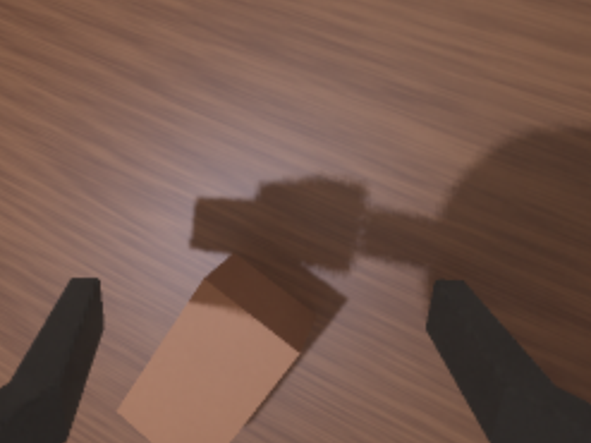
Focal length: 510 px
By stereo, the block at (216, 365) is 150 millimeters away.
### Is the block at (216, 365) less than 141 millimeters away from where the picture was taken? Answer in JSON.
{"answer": false}

